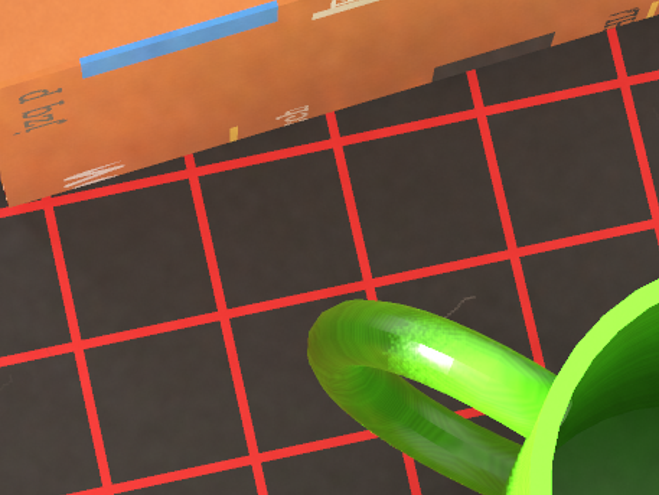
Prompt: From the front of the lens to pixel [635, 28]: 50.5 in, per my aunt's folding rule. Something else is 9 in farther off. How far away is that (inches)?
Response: 59.5 in

